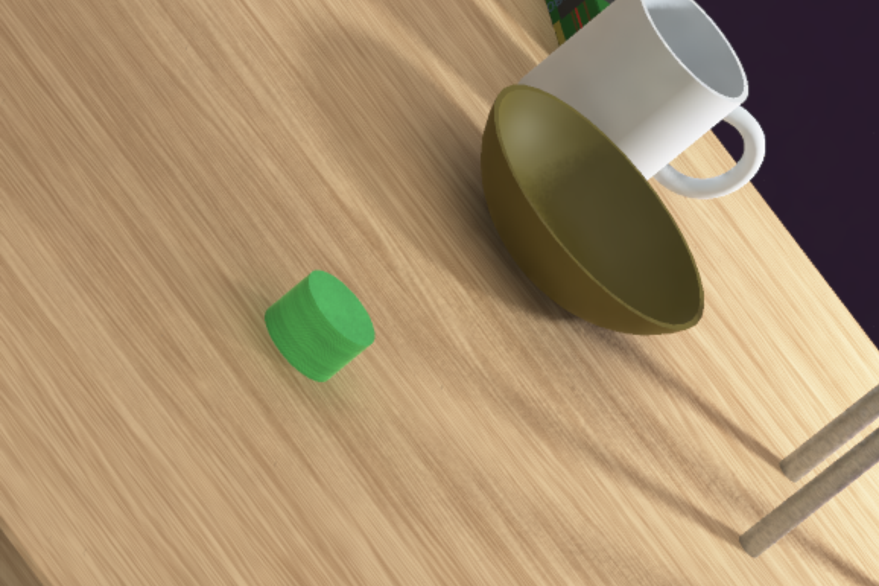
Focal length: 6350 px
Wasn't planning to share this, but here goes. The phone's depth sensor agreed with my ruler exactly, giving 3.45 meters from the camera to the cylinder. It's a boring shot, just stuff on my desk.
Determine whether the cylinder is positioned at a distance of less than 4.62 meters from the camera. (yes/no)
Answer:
yes
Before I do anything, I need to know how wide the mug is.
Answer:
0.14 meters
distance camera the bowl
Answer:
3.88 meters
